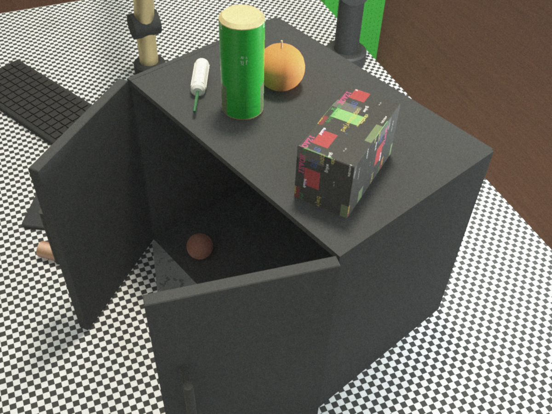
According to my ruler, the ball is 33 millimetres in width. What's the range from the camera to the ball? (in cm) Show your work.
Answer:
Real size ≈ 3.3 cm, as given
Edge pixels: (190, 237), (208, 255)
Size in the image = sqrt((208 - 190)^2 + (255 - 237)^2) = 25 px
Focal length ≈ 650 px
Distance from the camera = focal length * real size / size in the image = 650 * 3.3 / 25 = 85.8 cm
